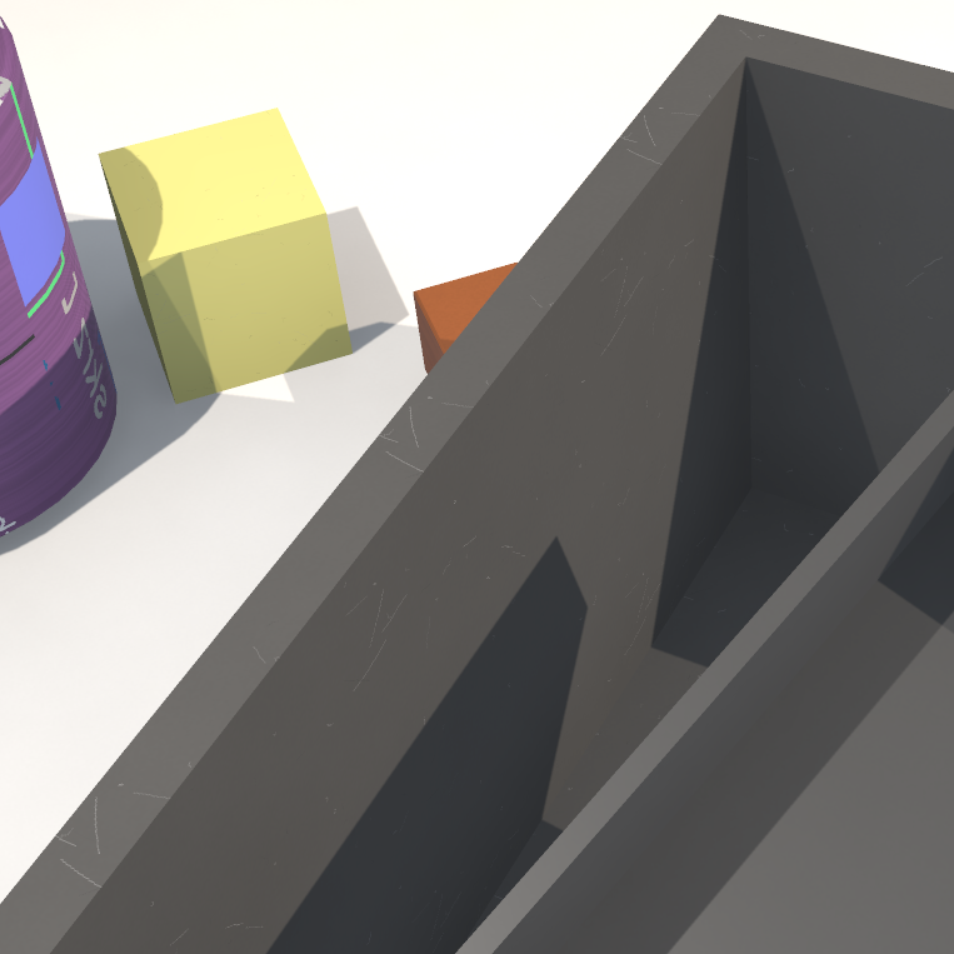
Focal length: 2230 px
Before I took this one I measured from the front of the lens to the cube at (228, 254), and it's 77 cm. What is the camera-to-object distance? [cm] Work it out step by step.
Distance ≈ 77.0 cm, as given
There's nothing to calculate: the depth is 77.0 cm.
